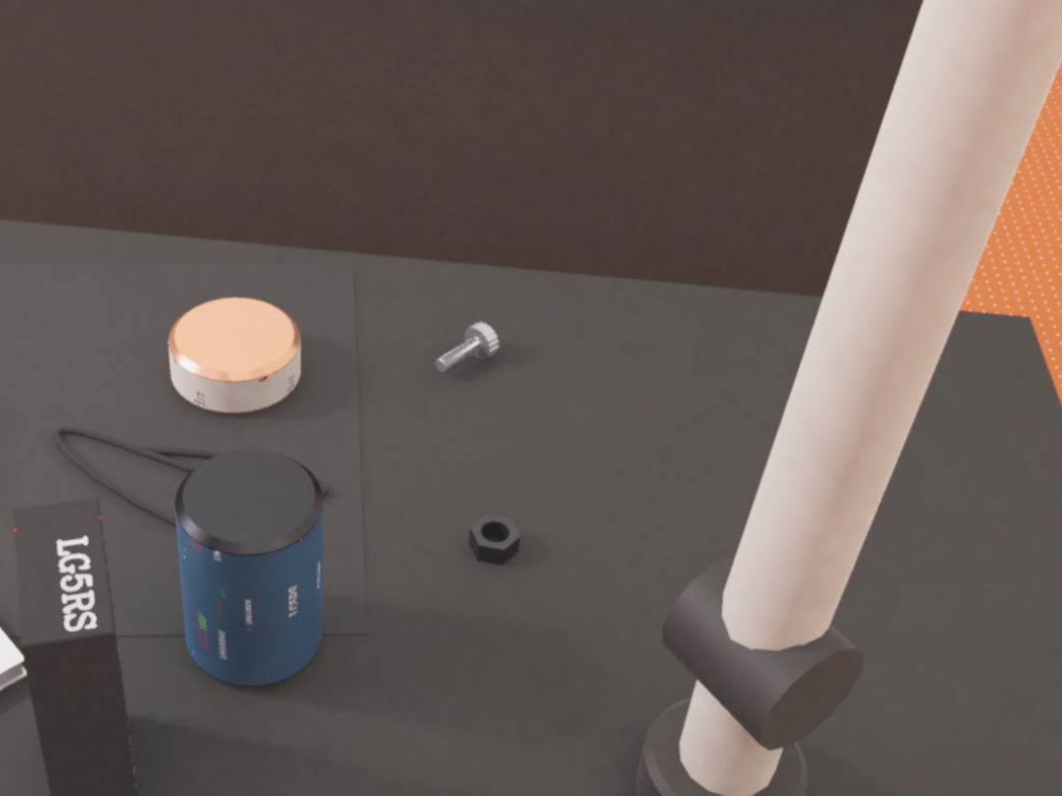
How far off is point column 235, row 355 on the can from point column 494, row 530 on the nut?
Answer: about 20.3 centimetres
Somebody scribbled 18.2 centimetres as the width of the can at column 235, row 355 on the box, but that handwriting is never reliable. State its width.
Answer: about 8.2 centimetres
